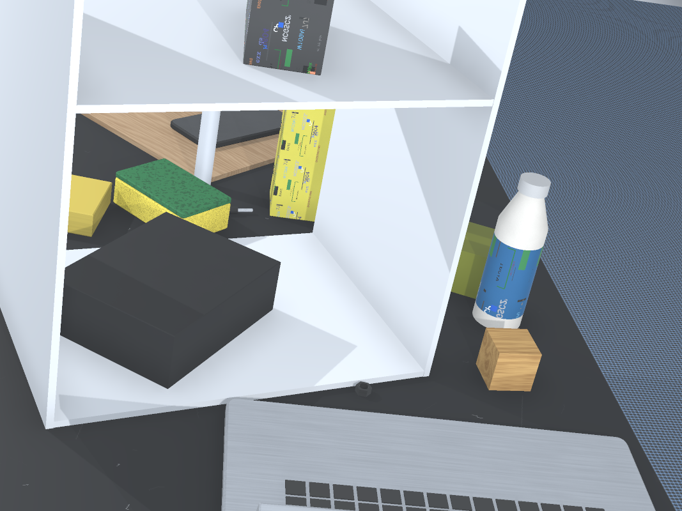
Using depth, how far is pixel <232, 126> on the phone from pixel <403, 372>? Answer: 51.5 cm
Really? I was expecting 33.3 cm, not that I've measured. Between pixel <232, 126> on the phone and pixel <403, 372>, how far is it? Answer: 51.5 cm
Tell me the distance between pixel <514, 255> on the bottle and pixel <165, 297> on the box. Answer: 34.8 cm
